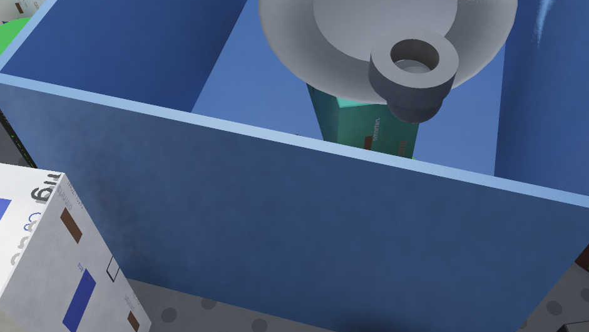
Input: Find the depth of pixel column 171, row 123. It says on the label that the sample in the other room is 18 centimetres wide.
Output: 27.8 centimetres
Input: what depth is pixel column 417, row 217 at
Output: 28.5 centimetres
